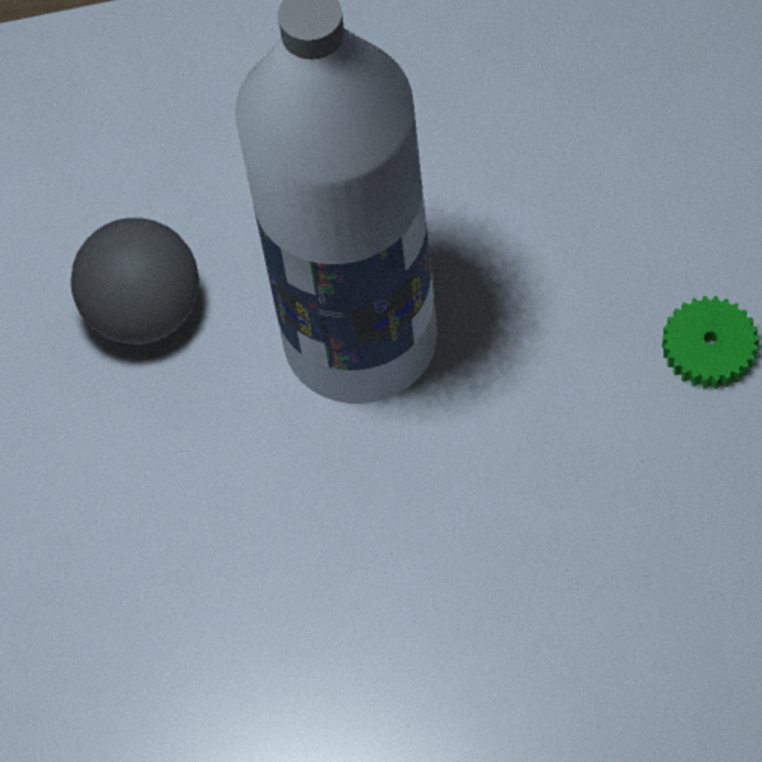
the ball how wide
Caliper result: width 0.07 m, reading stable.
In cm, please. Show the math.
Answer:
Real size ≈ 7.0 cm, as given
No estimate is needed, so the answer is 7.0 cm.
